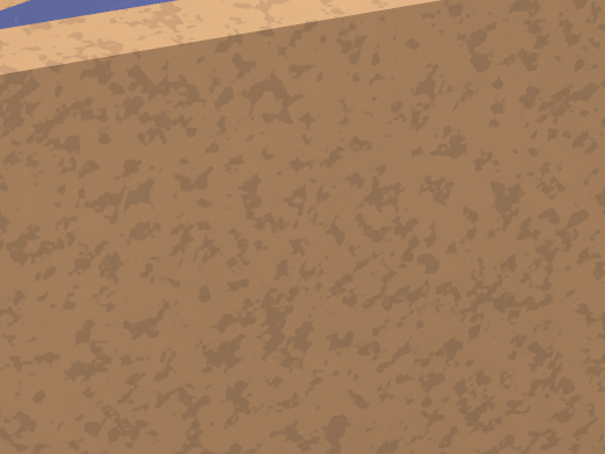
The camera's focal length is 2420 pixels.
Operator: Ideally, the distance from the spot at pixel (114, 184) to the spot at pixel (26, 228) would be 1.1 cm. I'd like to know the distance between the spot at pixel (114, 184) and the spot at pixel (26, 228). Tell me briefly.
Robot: Roughly 1.4 cm in a straight line.
